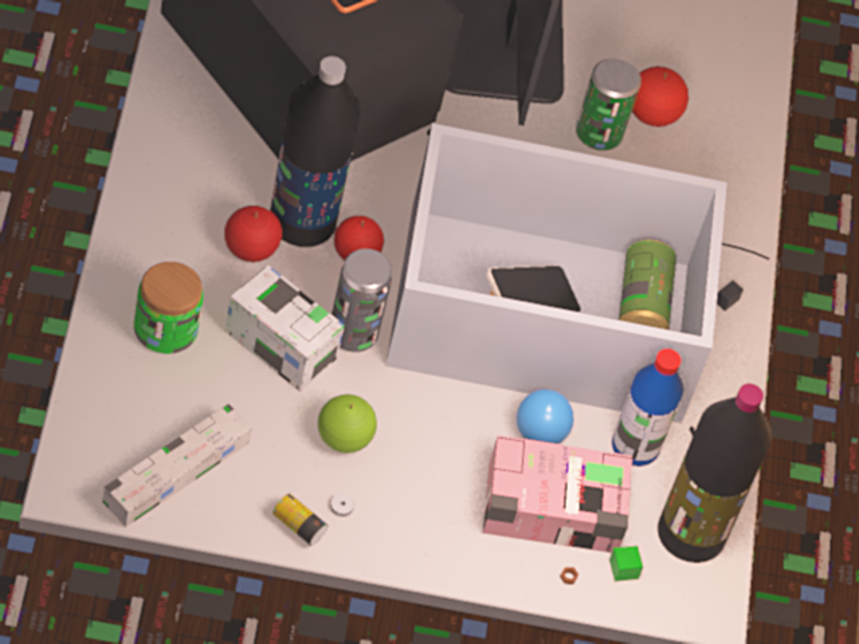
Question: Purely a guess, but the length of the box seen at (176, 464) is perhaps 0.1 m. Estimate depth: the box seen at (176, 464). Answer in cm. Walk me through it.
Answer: Physical size ≈ 19.8 cm
Endpoints: (110, 509), (244, 420)
Apparent size = √((244 − 110)² + (509 − 420)²) = 161 px
Focal length ≈ 3040 px
Depth = focal length × physical size / apparent size = 3040 × 19.8 / 161 = 373.9 cm
